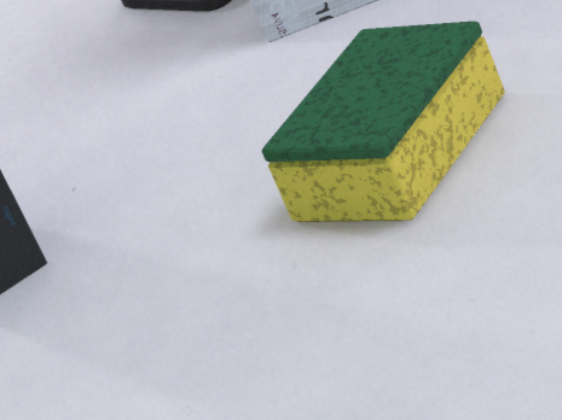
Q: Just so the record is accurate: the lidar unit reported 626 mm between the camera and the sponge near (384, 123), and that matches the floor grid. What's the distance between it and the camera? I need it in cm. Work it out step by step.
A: Depth = 62.6 cm (from the question)
No estimate is needed, so the answer is 62.6 cm.
